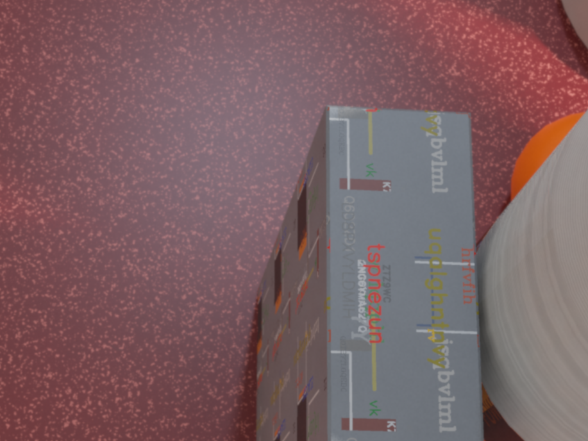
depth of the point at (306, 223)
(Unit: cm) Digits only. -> 38.7
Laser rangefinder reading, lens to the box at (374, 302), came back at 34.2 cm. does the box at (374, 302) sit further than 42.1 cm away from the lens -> No.
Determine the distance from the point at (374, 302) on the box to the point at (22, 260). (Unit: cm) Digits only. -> 21.3
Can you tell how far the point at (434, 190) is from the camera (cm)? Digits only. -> 35.4
